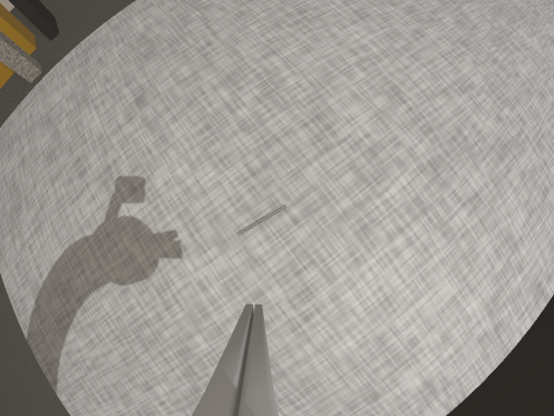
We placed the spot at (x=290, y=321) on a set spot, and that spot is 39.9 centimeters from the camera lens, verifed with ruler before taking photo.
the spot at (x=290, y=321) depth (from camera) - 39.9 centimeters.
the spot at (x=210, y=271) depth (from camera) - 41.8 centimeters.
